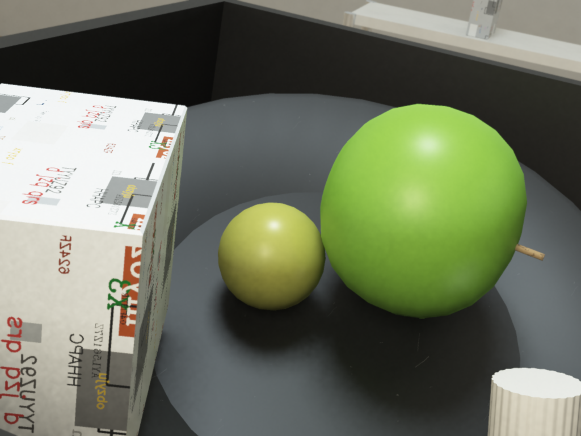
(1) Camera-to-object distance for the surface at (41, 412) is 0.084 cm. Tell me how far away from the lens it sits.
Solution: About 23.1 cm, going by the photo. Is 0.084 cm a typo?
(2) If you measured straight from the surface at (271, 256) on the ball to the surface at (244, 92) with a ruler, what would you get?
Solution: 21.5 cm
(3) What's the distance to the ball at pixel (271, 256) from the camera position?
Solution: 34.1 cm
